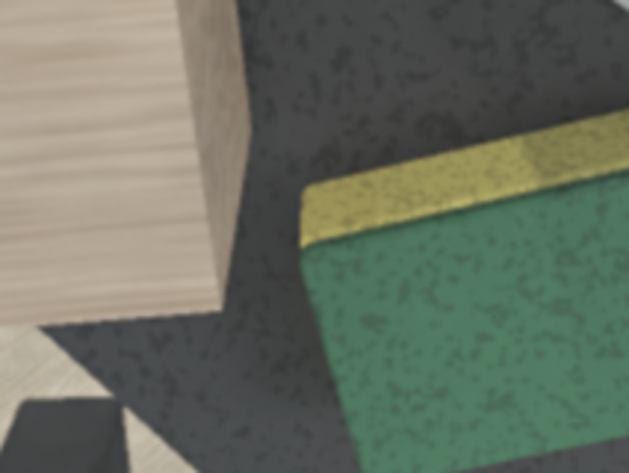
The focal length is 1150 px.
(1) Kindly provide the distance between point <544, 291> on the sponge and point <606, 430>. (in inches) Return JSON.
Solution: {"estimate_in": 1.4}
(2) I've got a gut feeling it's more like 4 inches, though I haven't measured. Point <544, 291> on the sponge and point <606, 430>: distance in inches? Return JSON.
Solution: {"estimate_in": 1.4}
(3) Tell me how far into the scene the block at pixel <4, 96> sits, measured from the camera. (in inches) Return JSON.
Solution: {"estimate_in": 6.3}
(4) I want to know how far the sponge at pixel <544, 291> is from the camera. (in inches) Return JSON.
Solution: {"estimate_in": 8.8}
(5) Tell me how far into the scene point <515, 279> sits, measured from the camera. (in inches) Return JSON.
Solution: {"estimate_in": 8.8}
